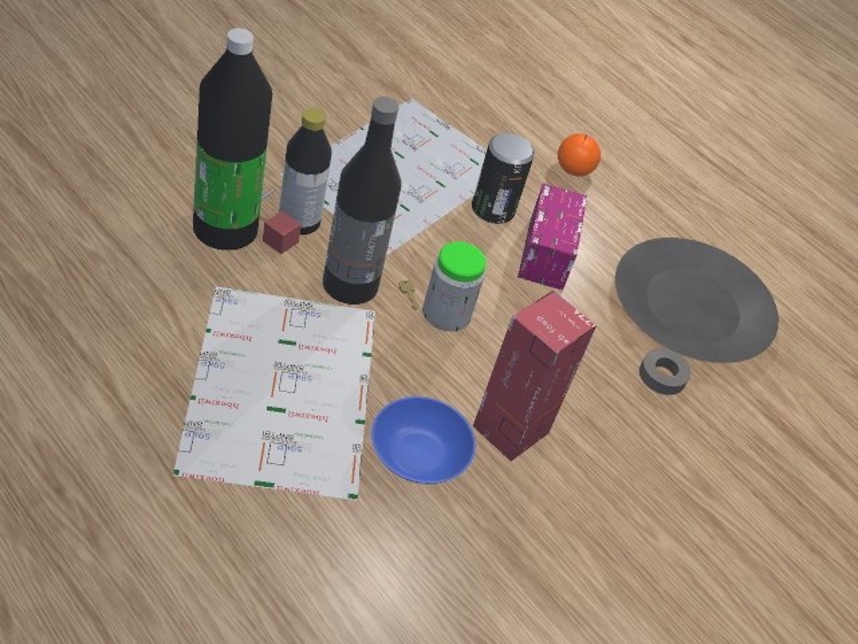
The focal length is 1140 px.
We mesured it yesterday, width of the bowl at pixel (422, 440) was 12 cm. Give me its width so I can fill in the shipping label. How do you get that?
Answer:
True span ≈ 12.0 cm (your figure)
So the width is 12.0 cm.
